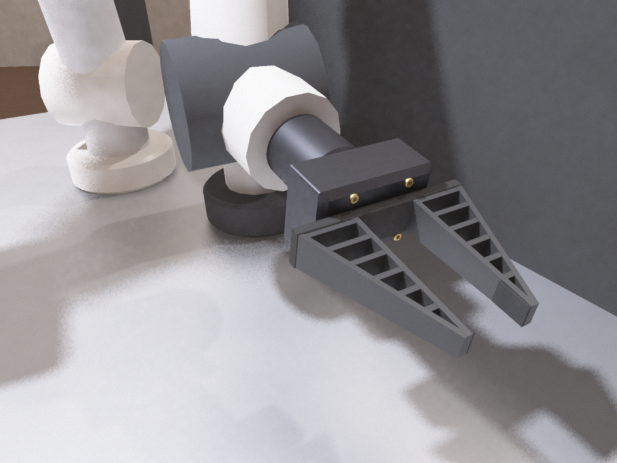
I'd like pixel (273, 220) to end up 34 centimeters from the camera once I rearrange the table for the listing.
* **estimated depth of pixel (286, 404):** 37.7 centimeters.
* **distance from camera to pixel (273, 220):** 54.9 centimeters.
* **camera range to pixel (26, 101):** 356.6 centimeters.
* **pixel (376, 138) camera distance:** 61 centimeters.
